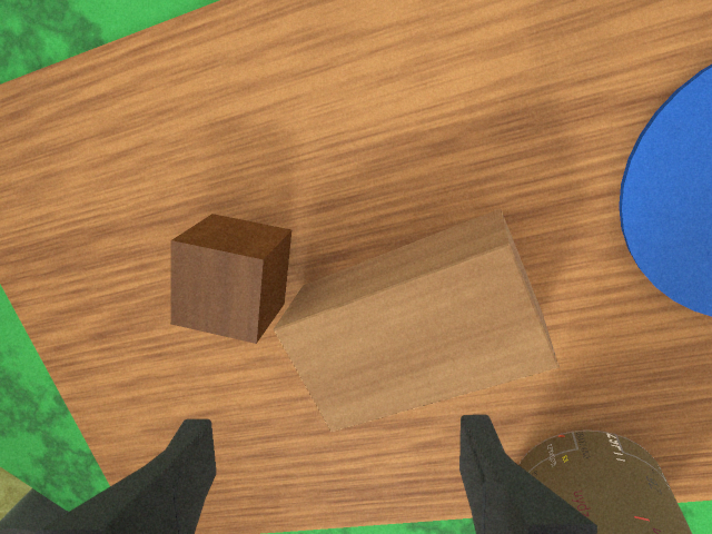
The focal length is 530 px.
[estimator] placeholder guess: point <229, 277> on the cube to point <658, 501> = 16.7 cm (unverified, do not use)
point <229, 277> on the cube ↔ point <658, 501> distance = 18.3 cm.
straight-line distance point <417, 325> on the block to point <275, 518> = 17.5 cm.
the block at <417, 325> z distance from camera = 18.9 cm.
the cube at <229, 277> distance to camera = 20.3 cm.
